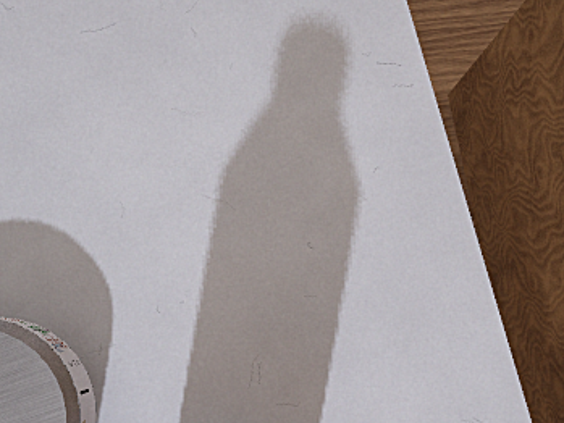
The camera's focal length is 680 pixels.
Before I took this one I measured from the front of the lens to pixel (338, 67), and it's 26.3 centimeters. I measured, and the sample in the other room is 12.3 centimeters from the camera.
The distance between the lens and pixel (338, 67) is 26.3 centimeters.
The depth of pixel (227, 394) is 24 centimeters.
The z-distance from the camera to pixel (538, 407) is 78.8 centimeters.
